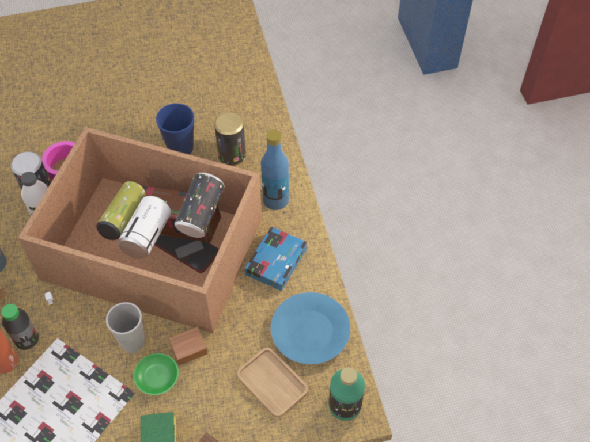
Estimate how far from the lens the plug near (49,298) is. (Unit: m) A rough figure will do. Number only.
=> 1.8
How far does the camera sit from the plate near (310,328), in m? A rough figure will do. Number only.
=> 1.7
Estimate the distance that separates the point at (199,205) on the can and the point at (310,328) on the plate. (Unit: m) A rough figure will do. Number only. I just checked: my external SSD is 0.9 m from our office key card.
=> 0.3
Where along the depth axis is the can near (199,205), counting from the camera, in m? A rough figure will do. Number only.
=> 1.7
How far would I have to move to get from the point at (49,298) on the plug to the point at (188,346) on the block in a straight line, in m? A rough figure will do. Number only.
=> 0.3
